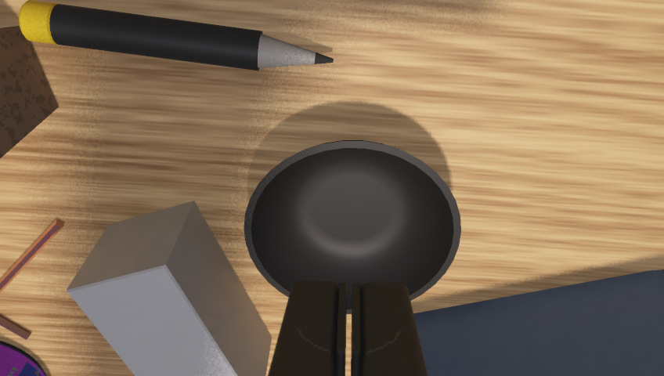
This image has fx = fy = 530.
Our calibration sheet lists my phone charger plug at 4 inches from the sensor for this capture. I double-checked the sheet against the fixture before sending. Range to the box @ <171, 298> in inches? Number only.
8
